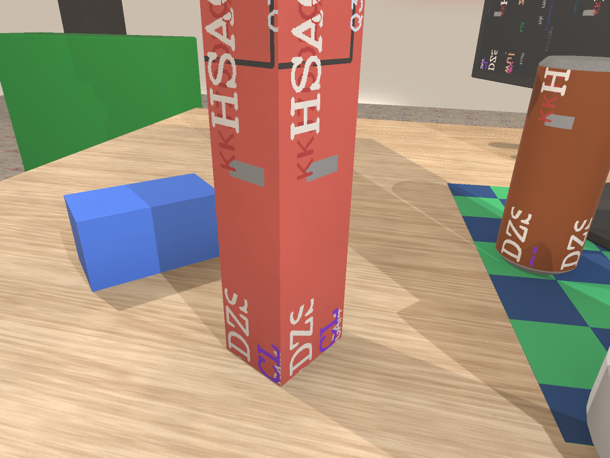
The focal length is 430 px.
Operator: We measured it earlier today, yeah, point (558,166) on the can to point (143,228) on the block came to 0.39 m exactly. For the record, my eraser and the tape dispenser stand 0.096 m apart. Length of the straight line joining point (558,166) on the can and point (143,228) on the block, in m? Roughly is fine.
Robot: 0.39 m.
